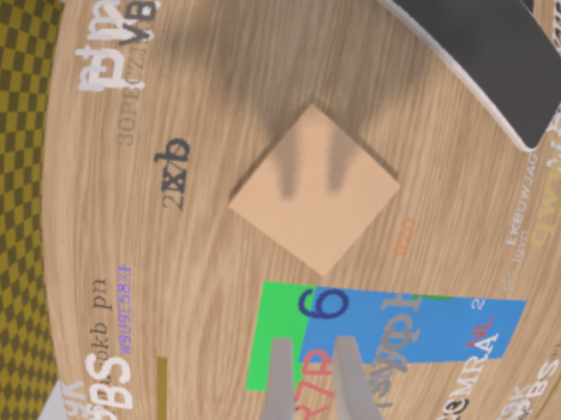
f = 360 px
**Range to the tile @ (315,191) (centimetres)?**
16.2 centimetres

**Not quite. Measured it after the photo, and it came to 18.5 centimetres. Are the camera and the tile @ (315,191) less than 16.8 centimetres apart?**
no

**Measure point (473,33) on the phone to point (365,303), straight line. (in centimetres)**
17.8 centimetres

